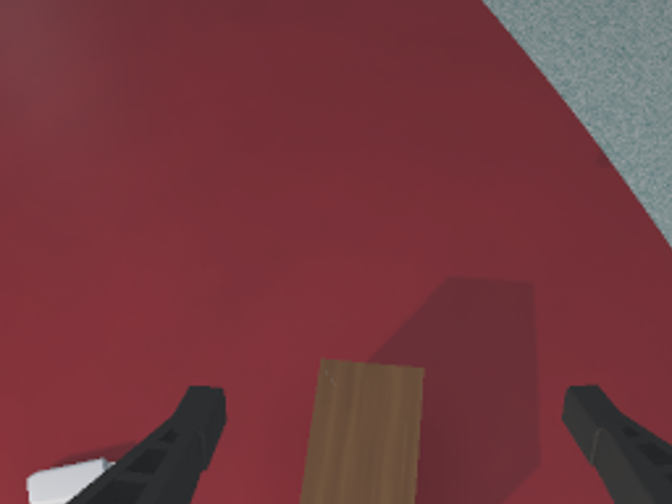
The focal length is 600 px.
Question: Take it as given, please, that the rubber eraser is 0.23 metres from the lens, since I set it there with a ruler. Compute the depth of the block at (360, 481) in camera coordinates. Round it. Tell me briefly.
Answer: About 0.2 metres from the camera.

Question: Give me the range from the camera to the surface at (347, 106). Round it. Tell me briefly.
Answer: Around 0.37 metres.

